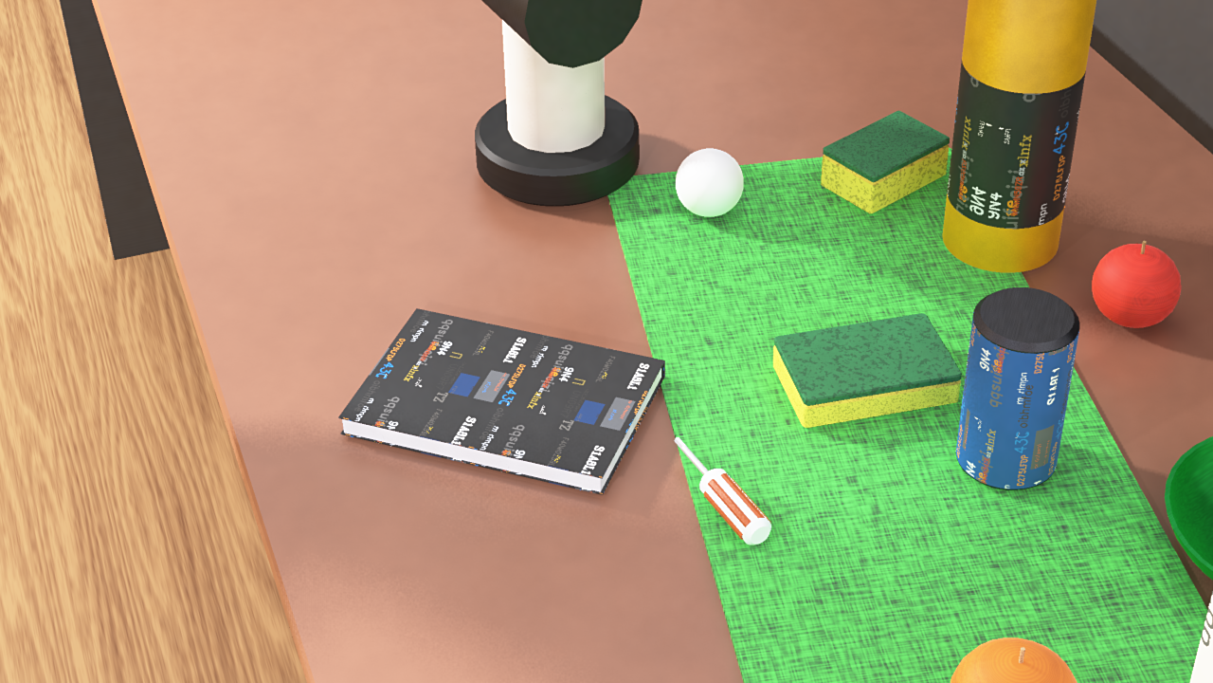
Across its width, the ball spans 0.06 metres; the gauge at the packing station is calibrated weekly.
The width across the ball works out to 0.06 metres.
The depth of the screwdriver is 1.43 metres.
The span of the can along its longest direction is 0.15 metres.
